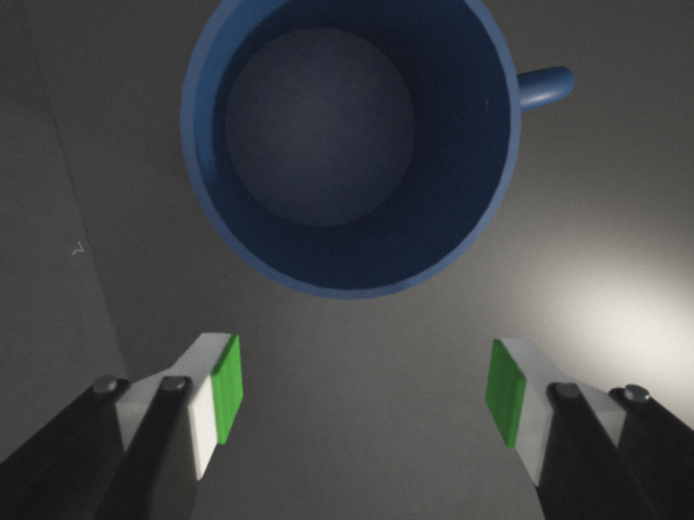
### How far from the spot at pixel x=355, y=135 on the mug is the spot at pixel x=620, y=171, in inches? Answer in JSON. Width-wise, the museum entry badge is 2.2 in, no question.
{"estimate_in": 6}

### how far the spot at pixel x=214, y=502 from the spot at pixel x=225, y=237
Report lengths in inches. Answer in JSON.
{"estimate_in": 8}

